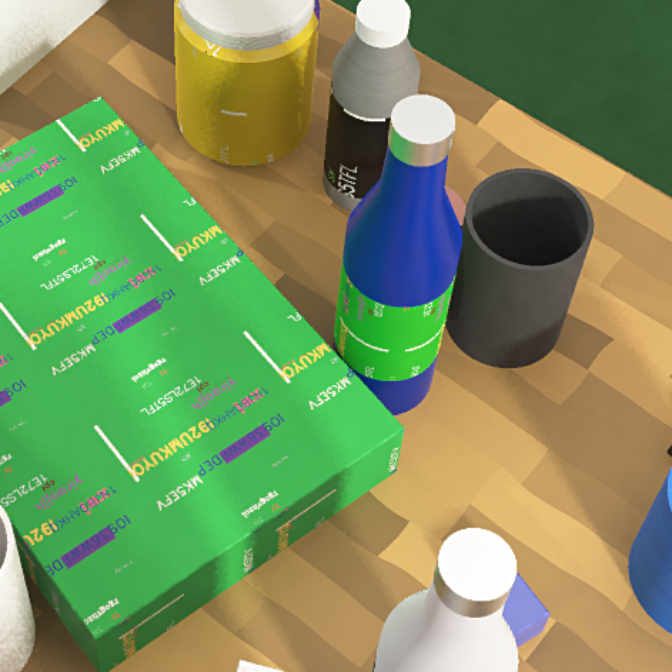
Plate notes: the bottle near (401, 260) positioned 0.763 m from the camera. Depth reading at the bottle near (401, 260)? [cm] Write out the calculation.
Depth ~ 76.3 cm, as given
There's nothing to calculate: the depth is 76.3 cm.
